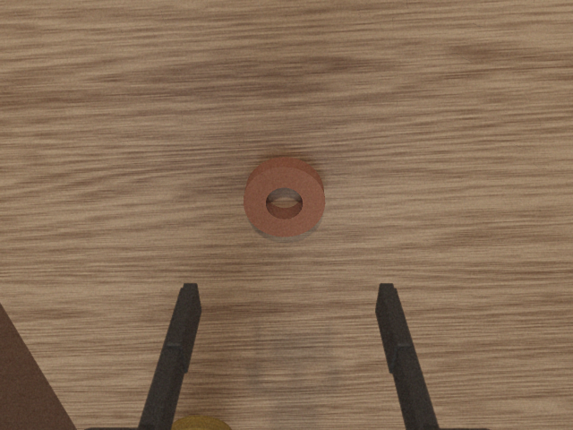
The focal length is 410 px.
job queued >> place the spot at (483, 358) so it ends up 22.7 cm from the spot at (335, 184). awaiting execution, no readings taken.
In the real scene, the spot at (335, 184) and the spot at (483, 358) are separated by 30.6 cm, point to point.
